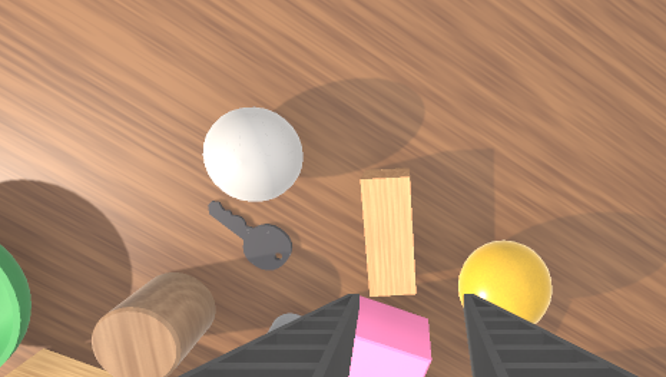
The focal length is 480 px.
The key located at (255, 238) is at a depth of 0.24m.
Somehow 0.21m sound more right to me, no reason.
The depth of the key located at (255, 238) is 0.24m.
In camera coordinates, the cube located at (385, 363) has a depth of 0.2m.
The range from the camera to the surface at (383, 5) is 0.21m.
